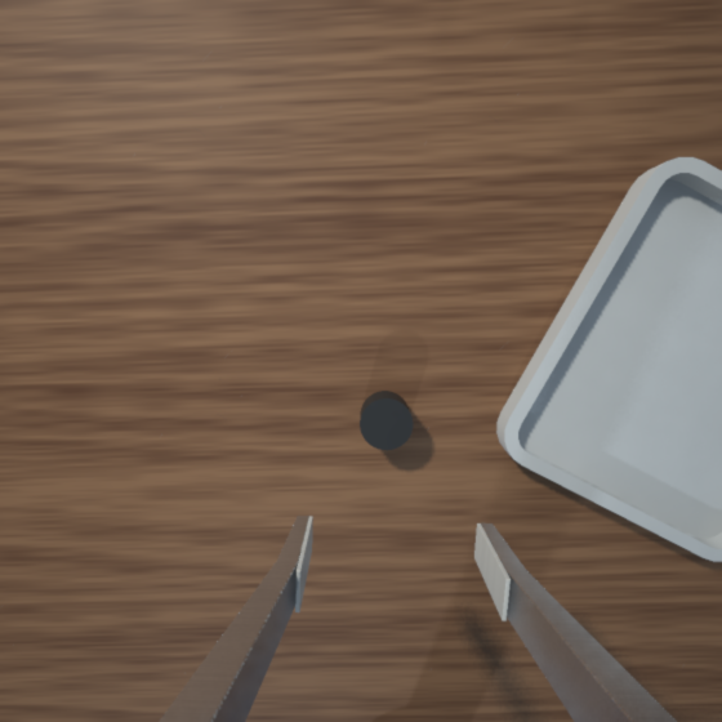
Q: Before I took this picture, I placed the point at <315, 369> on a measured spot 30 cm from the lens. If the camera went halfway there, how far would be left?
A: 15 cm.
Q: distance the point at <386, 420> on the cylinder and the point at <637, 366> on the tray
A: 18.1 cm.
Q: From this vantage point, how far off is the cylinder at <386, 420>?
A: 27.8 cm.
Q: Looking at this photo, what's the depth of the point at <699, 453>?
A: 30 cm.
